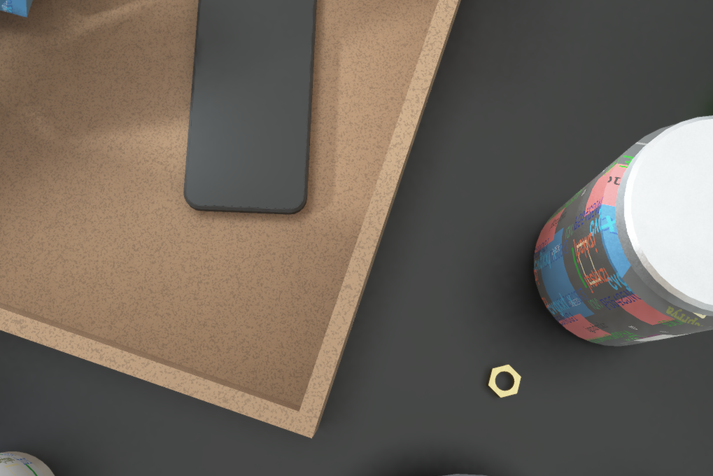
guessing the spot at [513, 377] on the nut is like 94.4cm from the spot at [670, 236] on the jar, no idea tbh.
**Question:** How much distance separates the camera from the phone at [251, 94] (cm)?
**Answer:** 48.5

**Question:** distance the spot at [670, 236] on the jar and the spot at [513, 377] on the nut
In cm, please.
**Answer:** 15.4

